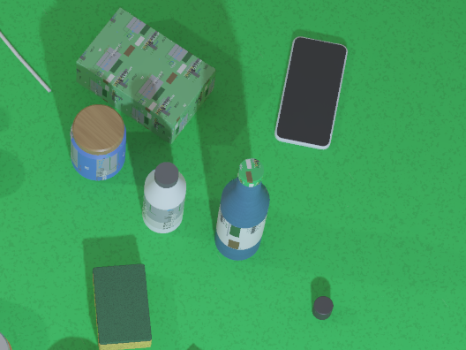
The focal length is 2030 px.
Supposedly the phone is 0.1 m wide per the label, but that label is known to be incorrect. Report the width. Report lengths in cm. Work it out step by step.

Depth ≈ 270.2 cm
Opposite edges: (283, 87), (338, 98)
Span in pixels = √((338 − 283)² + (98 − 87)²) = 56 px
Real span = depth × span in pixels ÷ focal length = 270.2 × 56 ÷ 2030 = 7.5 cm
